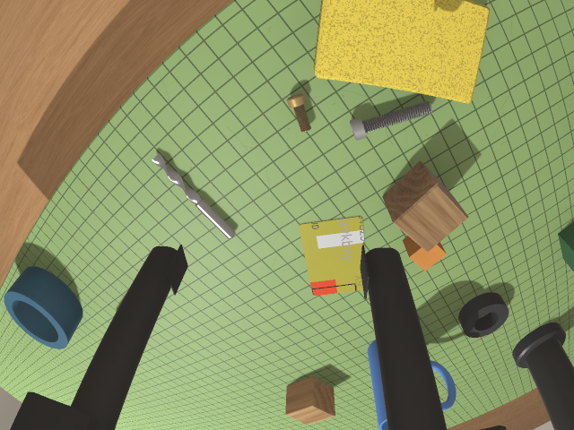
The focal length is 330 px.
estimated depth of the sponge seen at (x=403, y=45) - 16.5 cm
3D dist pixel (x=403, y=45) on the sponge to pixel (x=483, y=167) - 13.5 cm
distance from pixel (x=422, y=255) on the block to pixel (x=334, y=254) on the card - 7.9 cm
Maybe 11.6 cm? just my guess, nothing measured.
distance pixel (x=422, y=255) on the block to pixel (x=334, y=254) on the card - 7.9 cm
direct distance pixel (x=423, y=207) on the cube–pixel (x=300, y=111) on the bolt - 10.8 cm
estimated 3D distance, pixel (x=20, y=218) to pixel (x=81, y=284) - 138.9 cm
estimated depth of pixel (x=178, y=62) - 21.1 cm
